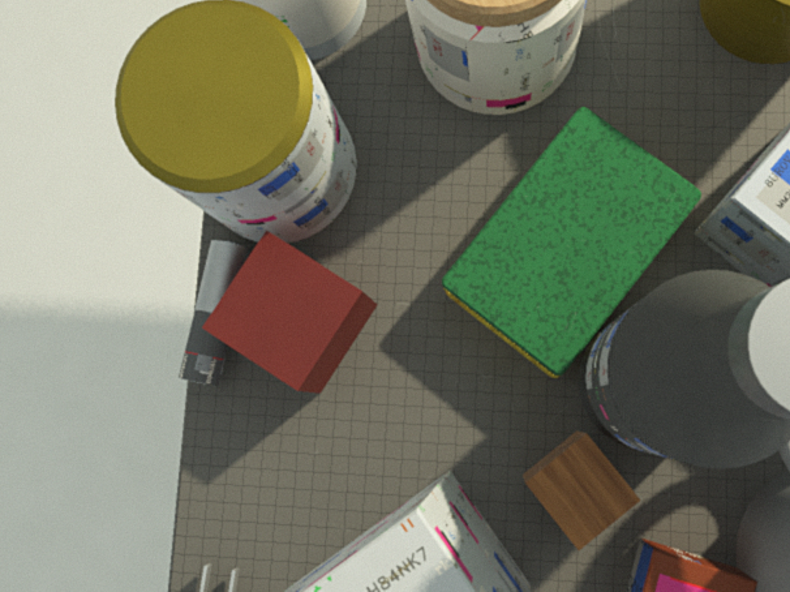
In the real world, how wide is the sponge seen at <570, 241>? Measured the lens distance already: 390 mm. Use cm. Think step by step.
Depth ≈ 39.0 cm (your figure)
Opposite edges: (510, 193), (630, 288)
Apparent span = √((630 − 510)² + (288 − 193)²) = 153 px
Focal length ≈ 910 px
True span = depth × apparent span / focal length = 39.0 × 153 / 910 = 6.6 cm
